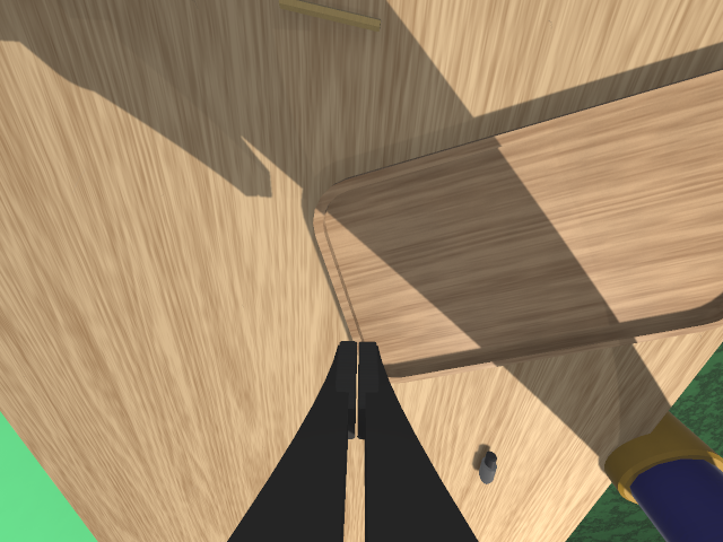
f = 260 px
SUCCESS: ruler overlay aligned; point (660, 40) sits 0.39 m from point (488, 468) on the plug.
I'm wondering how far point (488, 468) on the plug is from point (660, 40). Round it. 0.39 m
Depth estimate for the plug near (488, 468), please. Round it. 0.3 m
